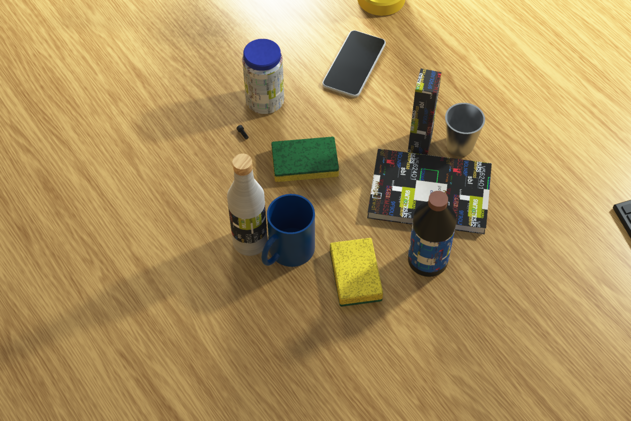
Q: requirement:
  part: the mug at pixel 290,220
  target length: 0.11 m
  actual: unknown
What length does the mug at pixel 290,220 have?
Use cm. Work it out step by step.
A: Distance from the camera: about 174.5 cm
Opposite edges: (287, 266), (290, 194)
Size in pixels = sqrt((290 - 287)^2 + (266 - 194)^2) = 72 px
Focal length: about 1050 px
Actual size = distance from the camera * size in pixels / focal length = 174.5 * 72 / 1050 = 12.0 cm
